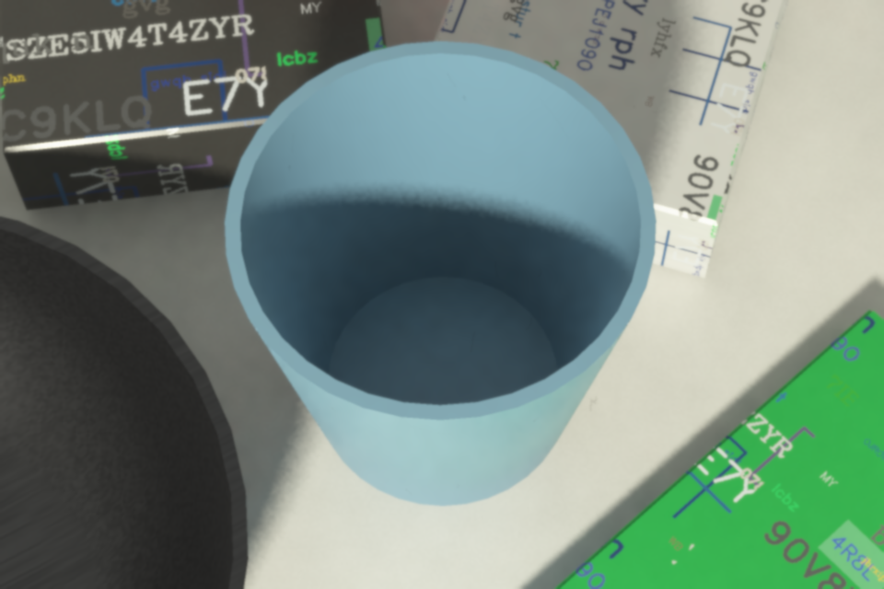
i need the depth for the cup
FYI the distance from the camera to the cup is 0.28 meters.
0.28 meters.
